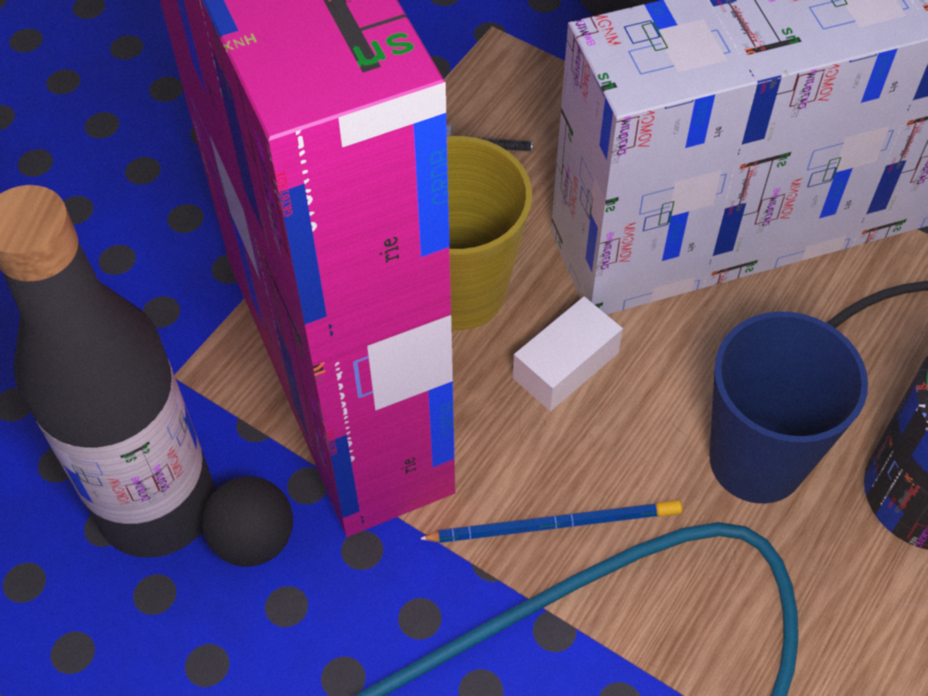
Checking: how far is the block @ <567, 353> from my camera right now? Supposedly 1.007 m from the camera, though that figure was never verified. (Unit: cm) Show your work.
Physical span ≈ 3.4 cm
Edges: (545, 328), (588, 377)
Span in pixels = √((588 − 545)² + (377 − 328)²) = 65 px
Focal length ≈ 1340 px
Distance from the camera = focal length × physical span / span in pixels = 1340 × 3.4 / 65 = 70.1 cm
